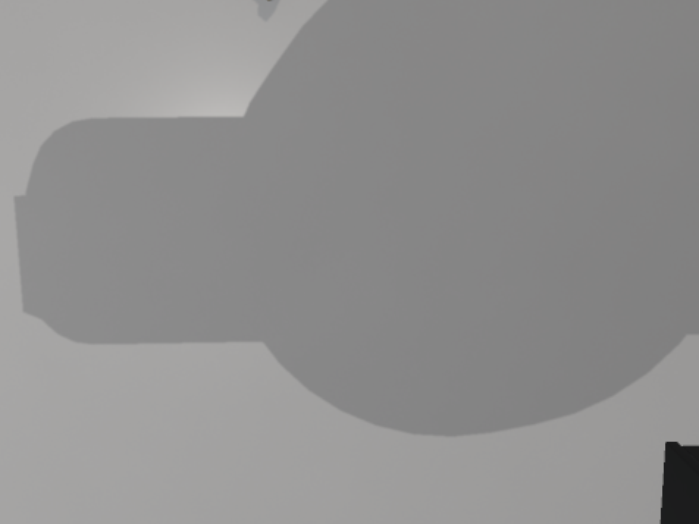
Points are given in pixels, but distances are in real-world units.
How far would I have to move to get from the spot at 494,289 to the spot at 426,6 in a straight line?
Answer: 6.7 centimetres
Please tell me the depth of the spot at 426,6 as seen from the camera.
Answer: 17 centimetres
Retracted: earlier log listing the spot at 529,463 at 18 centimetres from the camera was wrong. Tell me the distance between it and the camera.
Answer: 19.3 centimetres
